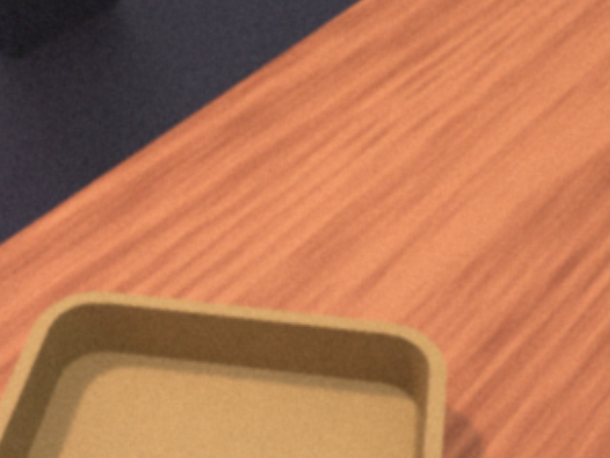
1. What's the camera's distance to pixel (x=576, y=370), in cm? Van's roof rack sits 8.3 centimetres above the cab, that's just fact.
approximately 33.2 centimeters
